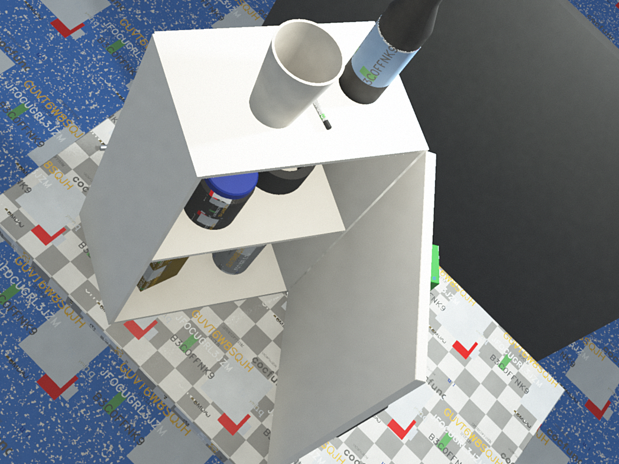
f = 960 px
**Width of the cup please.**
About 7.8 centimeters.

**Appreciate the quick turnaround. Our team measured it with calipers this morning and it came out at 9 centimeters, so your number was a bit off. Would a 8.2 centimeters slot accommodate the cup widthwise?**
No.

